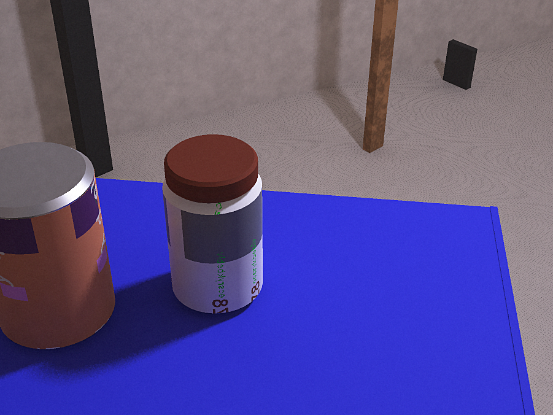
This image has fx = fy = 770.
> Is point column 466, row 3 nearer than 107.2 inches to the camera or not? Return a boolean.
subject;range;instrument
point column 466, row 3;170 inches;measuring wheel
false
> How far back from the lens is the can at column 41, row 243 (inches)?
18.9 inches
